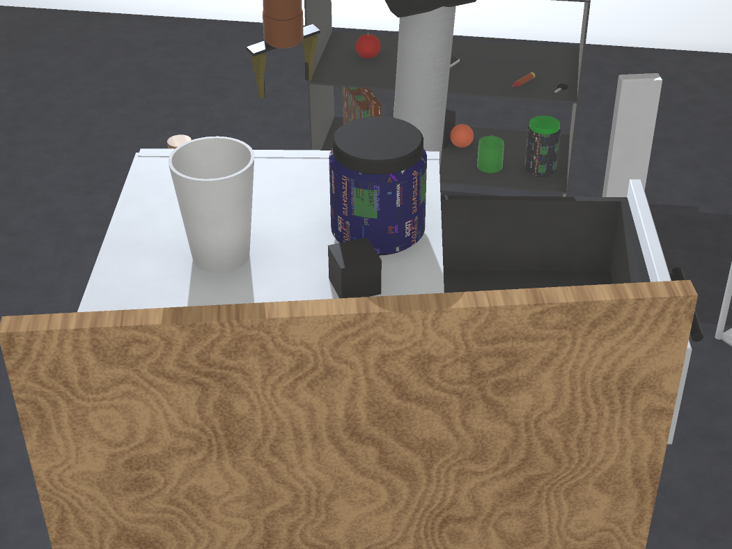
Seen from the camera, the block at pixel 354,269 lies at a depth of 99.3 centimeters.
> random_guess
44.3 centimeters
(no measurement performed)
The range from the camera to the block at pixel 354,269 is 99.3 centimeters.
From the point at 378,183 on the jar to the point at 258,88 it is 97.7 centimeters.
